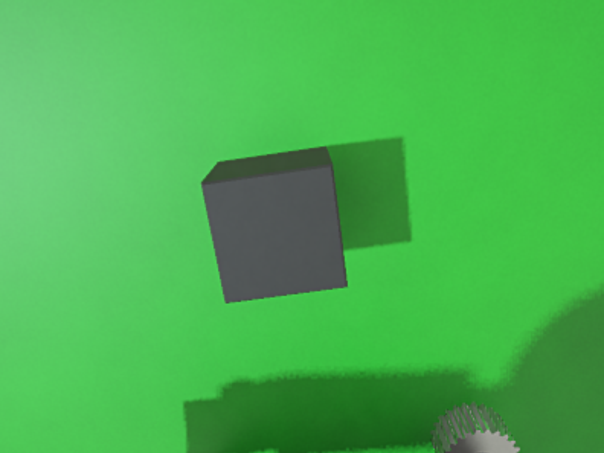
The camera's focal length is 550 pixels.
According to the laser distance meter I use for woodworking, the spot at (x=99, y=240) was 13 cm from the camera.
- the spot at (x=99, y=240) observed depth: 13 cm
